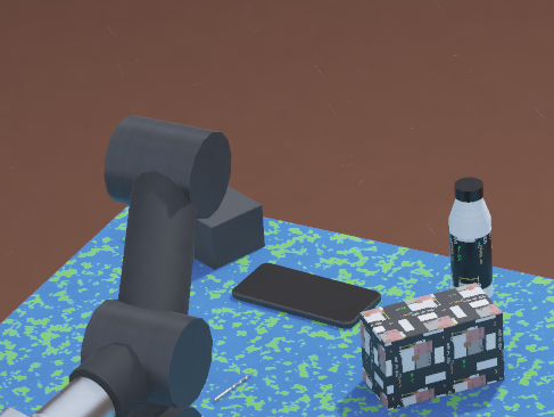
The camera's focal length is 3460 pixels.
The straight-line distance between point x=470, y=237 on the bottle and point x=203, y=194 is 1.7 feet.
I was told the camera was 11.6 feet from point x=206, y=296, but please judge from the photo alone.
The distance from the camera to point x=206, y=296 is 12 feet.
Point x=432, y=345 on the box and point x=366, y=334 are 0.2 feet apart.
